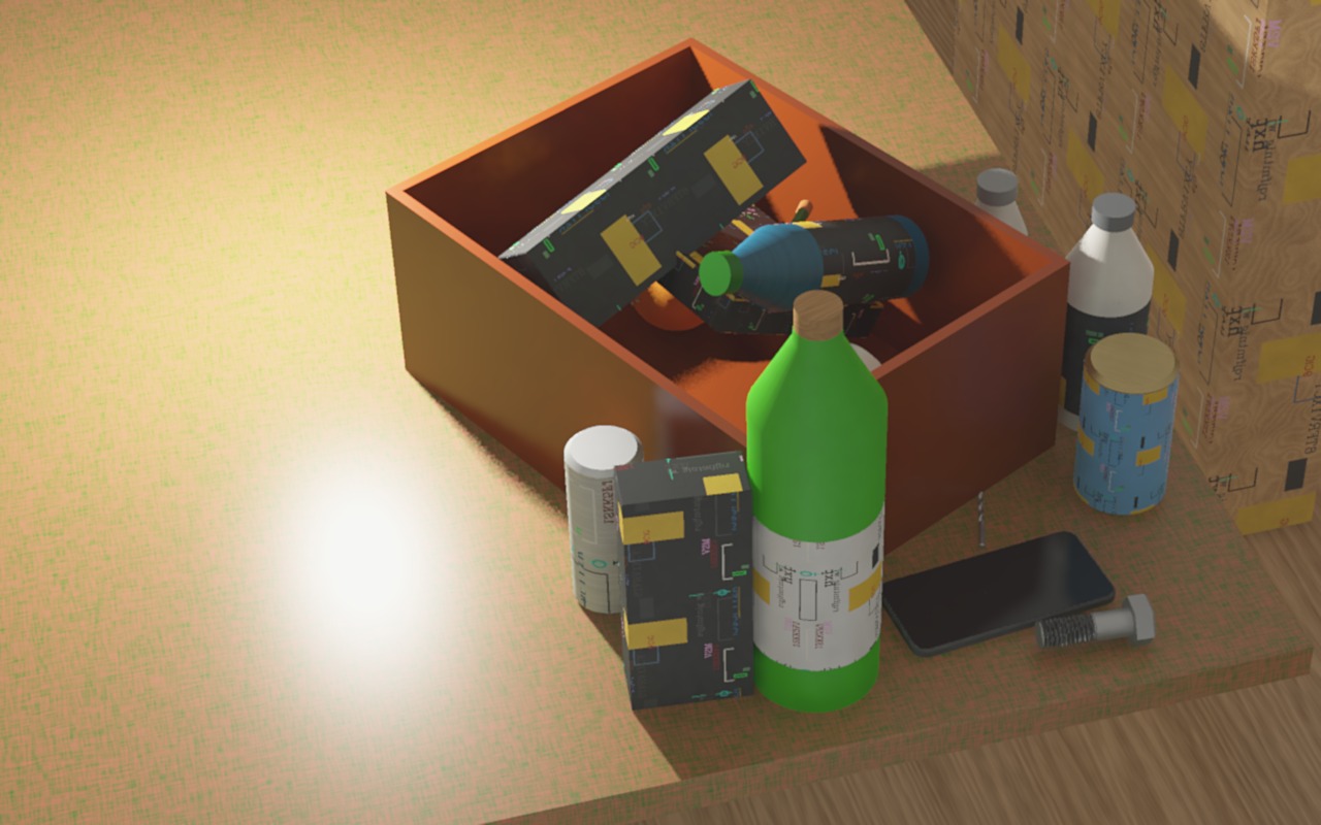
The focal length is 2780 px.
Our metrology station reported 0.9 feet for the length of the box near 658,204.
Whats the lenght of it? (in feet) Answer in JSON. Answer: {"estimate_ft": 0.9}
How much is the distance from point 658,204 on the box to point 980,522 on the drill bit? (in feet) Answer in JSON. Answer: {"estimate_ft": 1.3}
